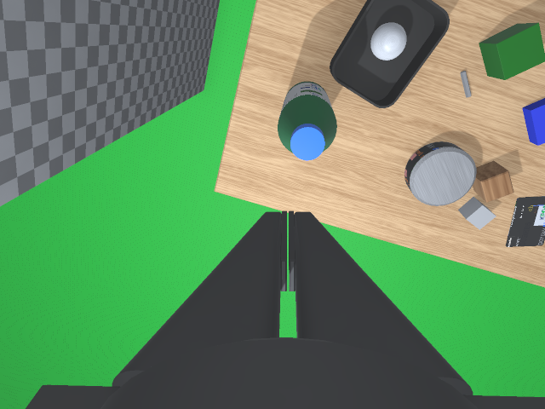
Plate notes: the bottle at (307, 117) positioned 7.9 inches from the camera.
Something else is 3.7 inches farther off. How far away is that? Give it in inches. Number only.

11.6

